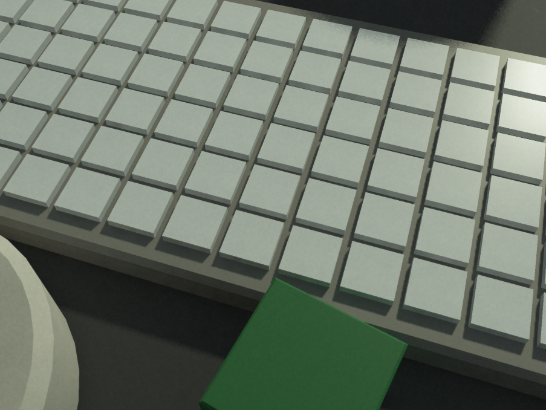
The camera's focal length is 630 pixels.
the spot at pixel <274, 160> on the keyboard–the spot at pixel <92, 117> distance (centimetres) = 6.8
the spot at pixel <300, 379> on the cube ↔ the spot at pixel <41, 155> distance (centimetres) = 12.4
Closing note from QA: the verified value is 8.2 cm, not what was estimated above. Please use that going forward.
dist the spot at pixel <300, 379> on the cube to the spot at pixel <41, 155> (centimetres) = 8.2
